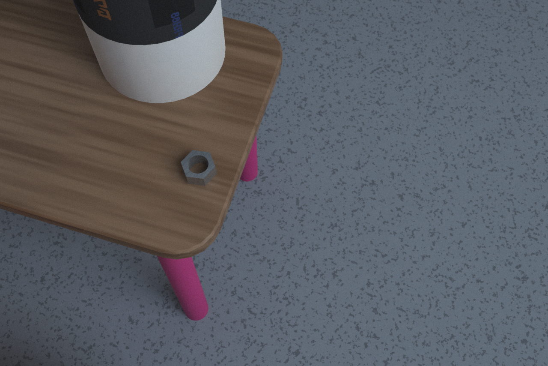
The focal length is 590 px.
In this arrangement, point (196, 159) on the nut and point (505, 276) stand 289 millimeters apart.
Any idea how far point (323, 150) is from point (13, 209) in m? It comes to 0.283 m.
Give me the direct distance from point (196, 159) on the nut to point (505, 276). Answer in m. I get 0.289 m.
